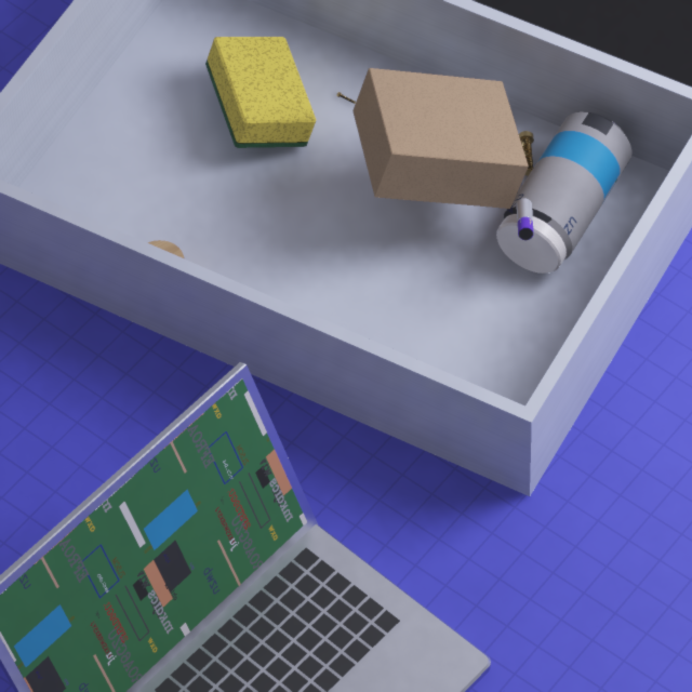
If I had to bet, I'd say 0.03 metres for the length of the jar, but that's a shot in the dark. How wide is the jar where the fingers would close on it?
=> 0.07 metres
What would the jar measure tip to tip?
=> 0.16 metres
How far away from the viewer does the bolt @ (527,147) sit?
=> 2.89 metres
